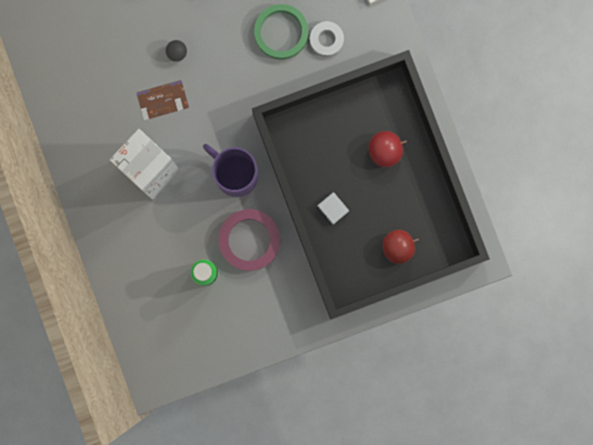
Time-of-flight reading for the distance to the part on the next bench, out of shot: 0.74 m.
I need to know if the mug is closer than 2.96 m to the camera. Yes.
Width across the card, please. It measures about 0.05 m.
